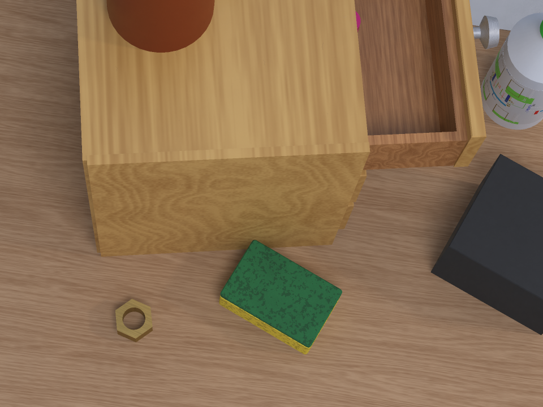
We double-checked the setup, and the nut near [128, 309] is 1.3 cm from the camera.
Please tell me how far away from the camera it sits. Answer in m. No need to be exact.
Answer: It looks closer to 1.32 m, so I'd double-check that 1.3 cm.
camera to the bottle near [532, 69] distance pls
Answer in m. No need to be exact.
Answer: About 1.3 m
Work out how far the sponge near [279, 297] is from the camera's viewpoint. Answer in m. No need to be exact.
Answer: About 1.31 m
